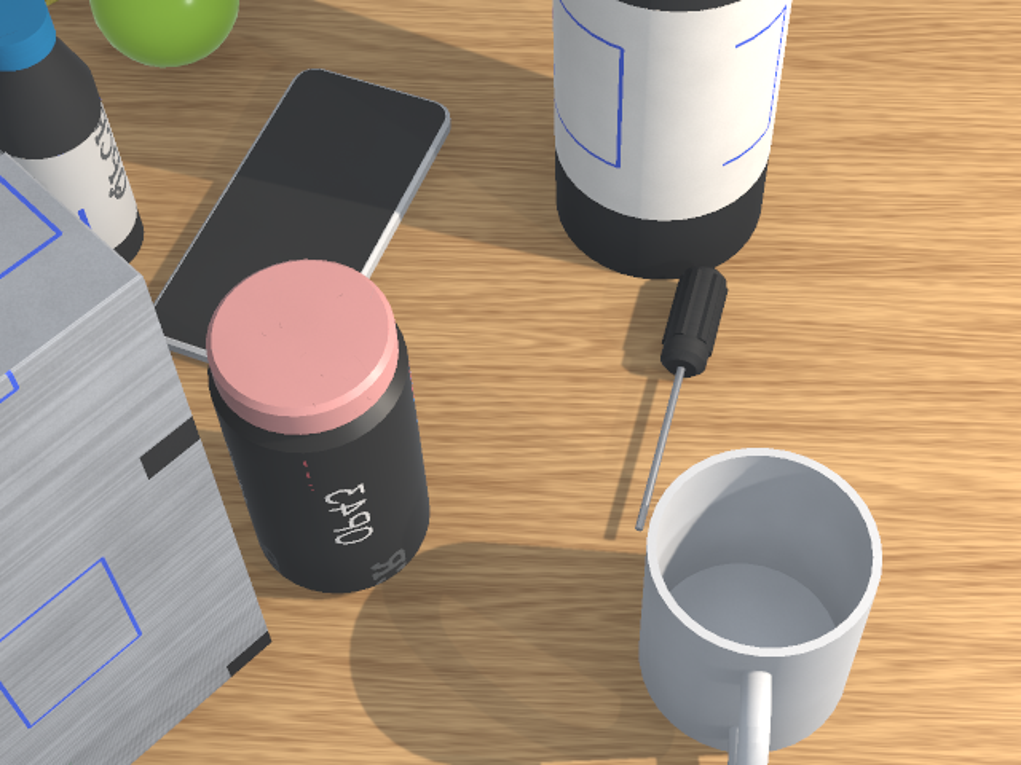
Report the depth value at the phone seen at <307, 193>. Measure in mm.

In camera coordinates, the phone seen at <307, 193> has a depth of 745 mm.

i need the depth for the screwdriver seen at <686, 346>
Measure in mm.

The screwdriver seen at <686, 346> sits 684 mm from the camera.

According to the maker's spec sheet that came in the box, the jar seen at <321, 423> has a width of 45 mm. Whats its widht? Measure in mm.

The width of the jar seen at <321, 423> is 45 mm.

